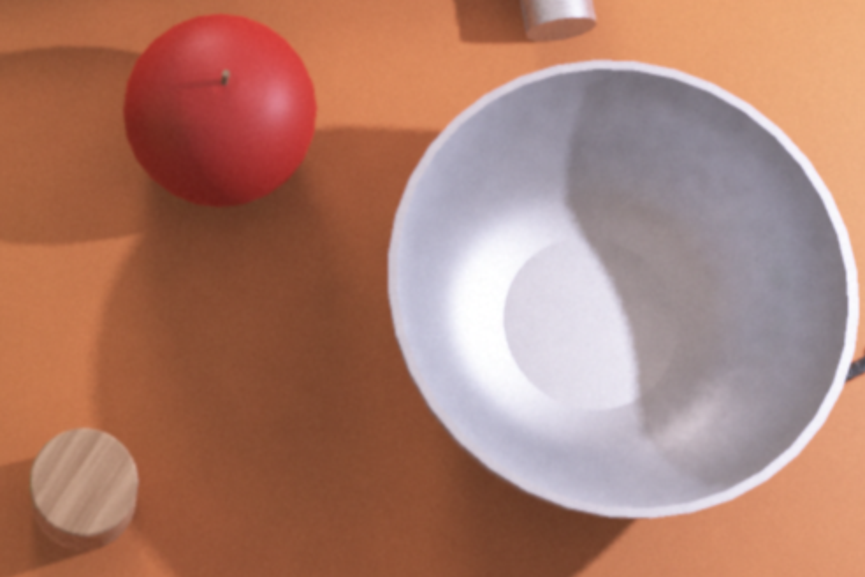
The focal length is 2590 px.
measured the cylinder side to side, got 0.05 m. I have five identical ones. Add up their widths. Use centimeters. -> Going by the figure you gave, it's 25 centimeters.
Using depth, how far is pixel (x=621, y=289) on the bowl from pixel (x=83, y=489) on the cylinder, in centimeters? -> It comes to 29.5 centimeters.
